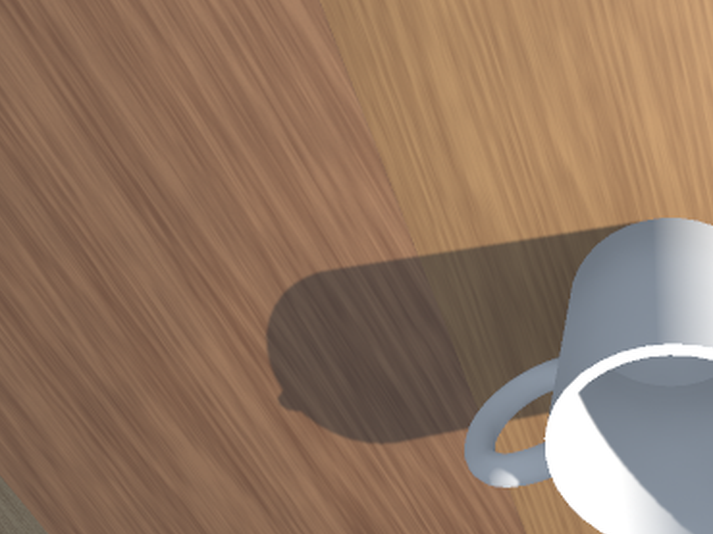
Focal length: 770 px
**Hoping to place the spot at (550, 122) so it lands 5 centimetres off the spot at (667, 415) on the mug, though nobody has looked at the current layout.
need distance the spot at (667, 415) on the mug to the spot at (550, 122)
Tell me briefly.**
About 10.5 centimetres.

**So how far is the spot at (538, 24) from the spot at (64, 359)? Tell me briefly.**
About 25.8 centimetres, straight-line.

